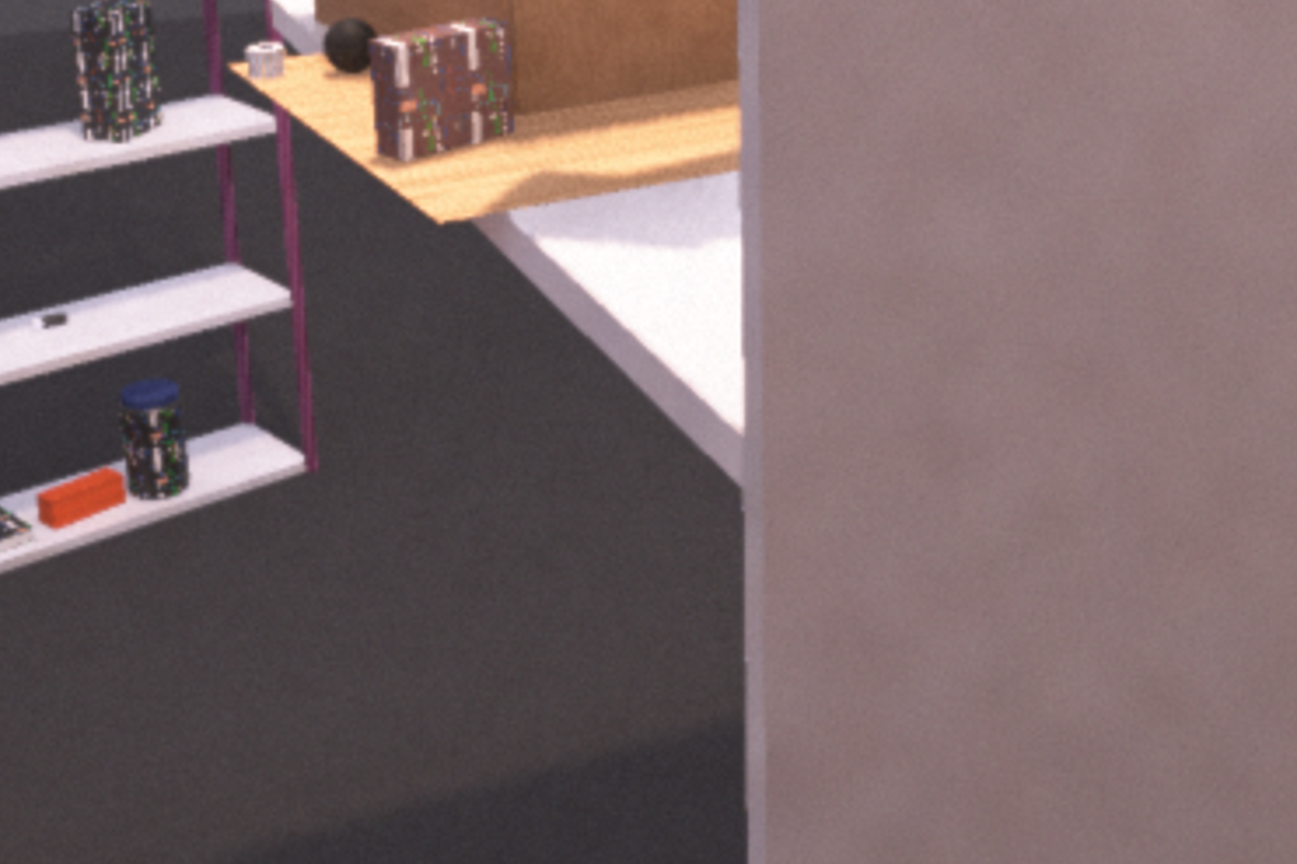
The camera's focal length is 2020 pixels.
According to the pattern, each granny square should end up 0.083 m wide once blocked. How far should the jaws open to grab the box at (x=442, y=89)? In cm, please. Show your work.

Distance ≈ 127.1 cm
Edge pixels: (372, 94), (508, 84)
Span in pixels = √((508 − 372)² + (94 − 84)²) = 136 px
Actual span = distance × span in pixels / focal length = 127.1 × 136 / 2020 = 8.6 cm
